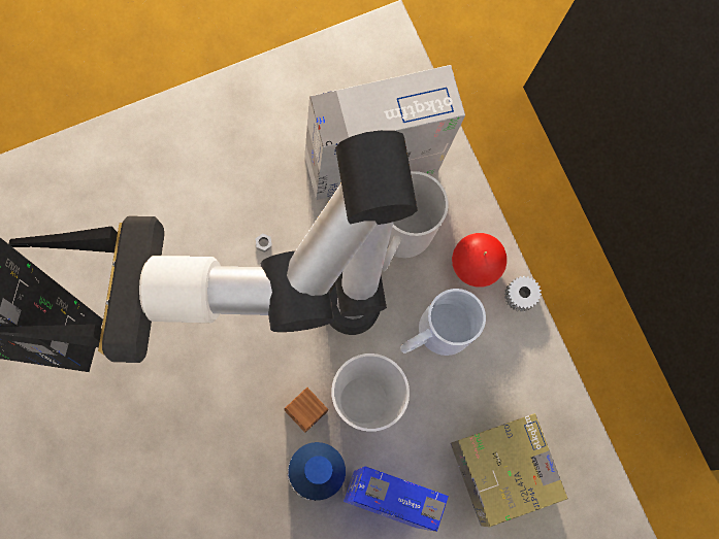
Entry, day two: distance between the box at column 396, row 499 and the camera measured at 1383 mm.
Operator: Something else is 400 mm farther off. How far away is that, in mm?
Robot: 1783
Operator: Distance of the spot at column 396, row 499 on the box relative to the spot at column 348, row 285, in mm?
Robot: 287
